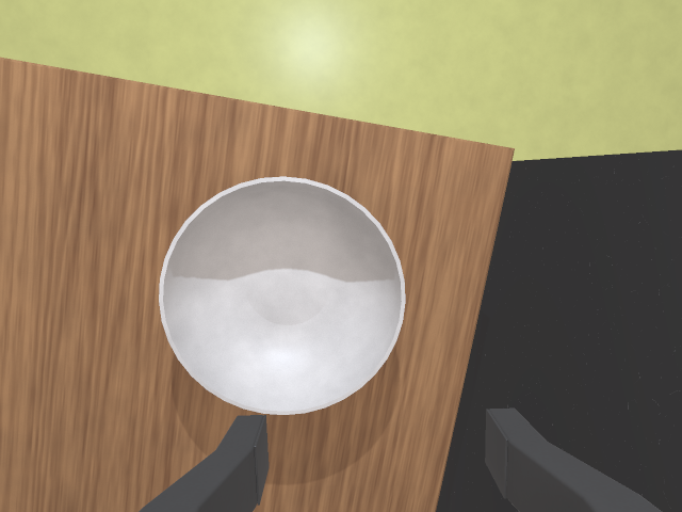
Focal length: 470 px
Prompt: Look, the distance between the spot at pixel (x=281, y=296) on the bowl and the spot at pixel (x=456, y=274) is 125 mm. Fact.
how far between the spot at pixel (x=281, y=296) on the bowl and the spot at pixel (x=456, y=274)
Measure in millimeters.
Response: 125

